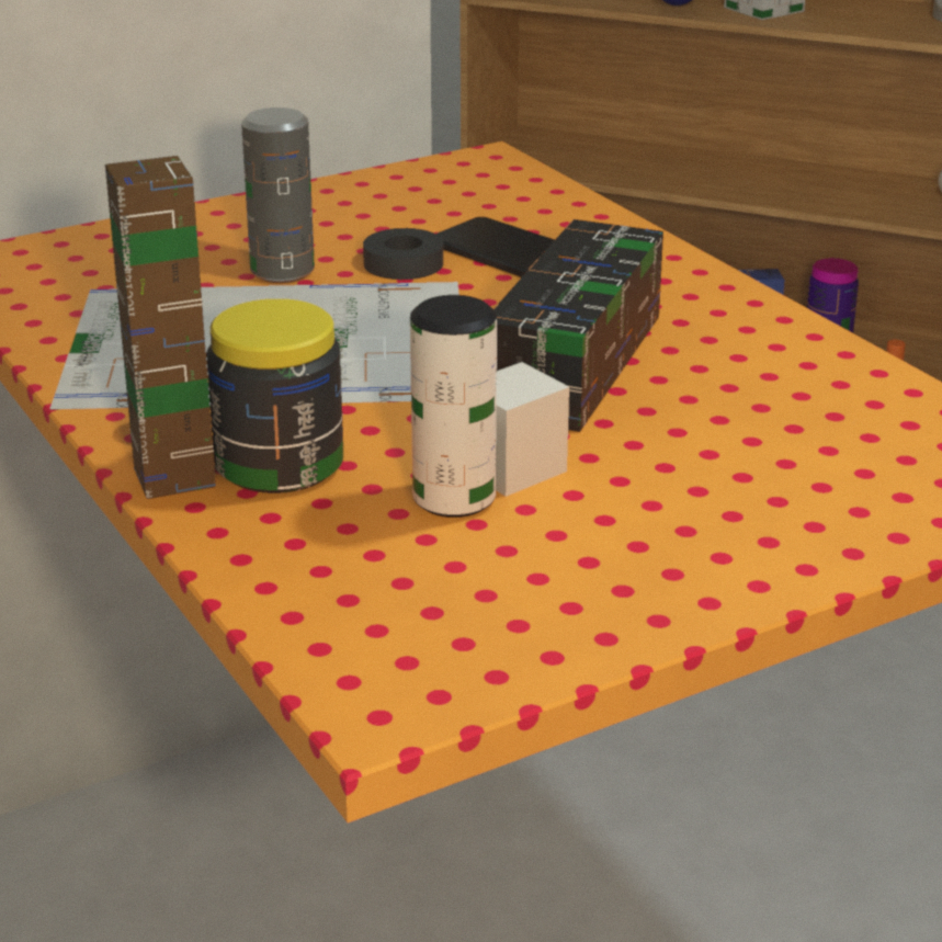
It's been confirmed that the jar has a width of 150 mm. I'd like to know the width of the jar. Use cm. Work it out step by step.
Real span = 15.0 cm (from the question)
There's nothing to calculate: the width is 15.0 cm.
